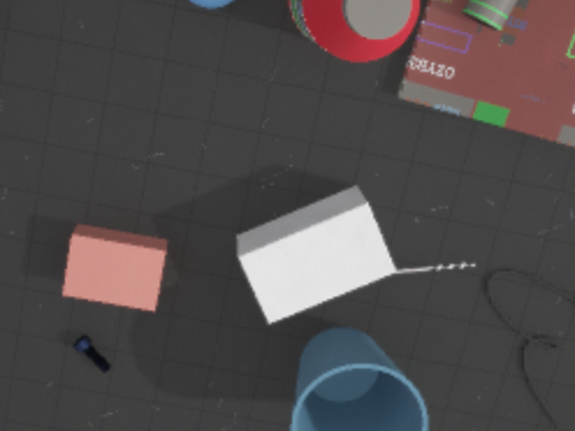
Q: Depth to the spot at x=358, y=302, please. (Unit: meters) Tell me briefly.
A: Somewhere near 0.597 meters.
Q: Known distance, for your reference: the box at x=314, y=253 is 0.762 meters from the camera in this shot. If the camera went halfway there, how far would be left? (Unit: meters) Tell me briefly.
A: Going by the figure you gave, it's 0.381 meters.
